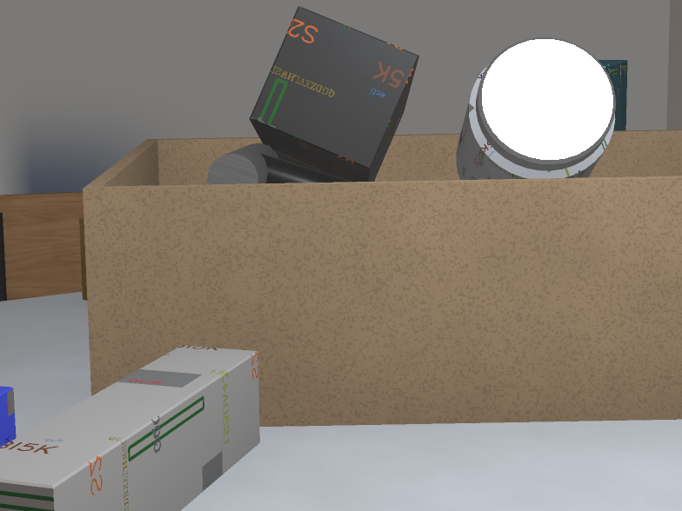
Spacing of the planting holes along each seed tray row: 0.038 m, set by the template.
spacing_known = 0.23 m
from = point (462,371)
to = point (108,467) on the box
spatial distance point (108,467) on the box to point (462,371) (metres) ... 0.23
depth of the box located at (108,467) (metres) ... 0.452
